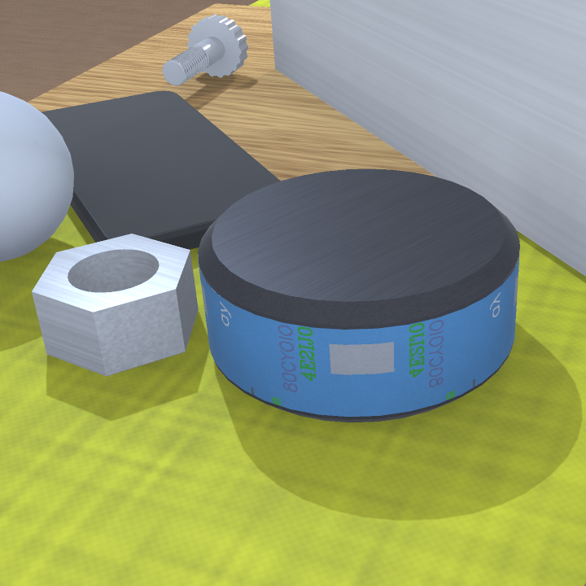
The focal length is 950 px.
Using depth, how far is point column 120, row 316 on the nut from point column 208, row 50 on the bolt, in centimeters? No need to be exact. 23cm
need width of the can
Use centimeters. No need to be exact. 8cm
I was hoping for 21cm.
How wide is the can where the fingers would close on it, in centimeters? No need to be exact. 8cm
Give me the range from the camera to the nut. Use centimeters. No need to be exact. 25cm
